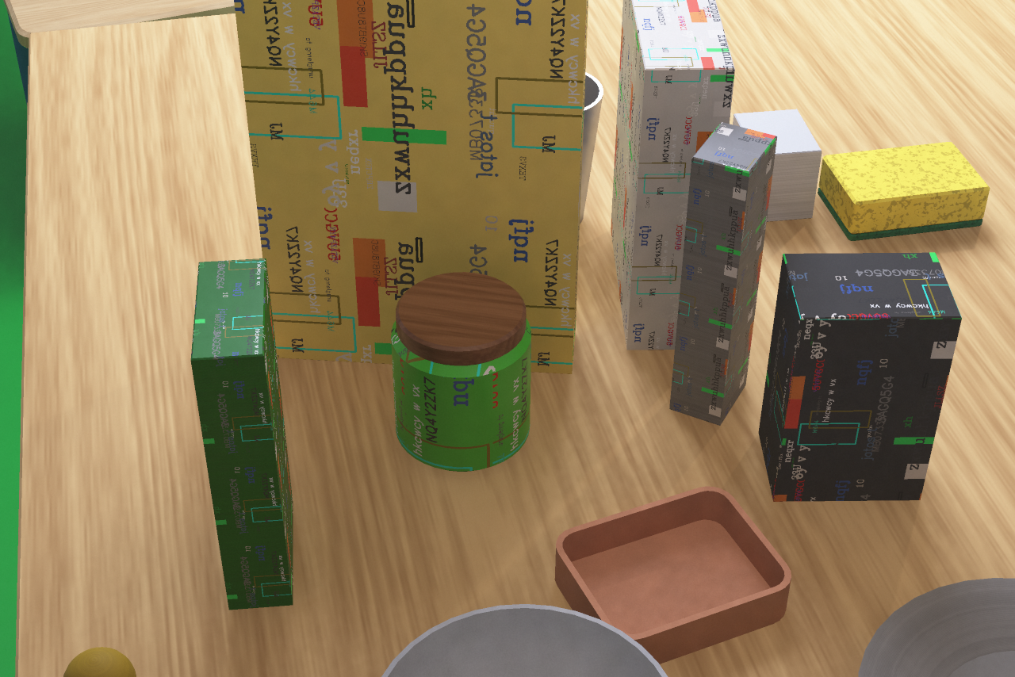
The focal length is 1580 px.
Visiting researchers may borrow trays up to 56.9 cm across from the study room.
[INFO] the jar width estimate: 8.7 cm
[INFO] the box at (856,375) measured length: 16.1 cm
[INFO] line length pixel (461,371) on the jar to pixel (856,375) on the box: 23.9 cm
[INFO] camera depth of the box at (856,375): 94.5 cm
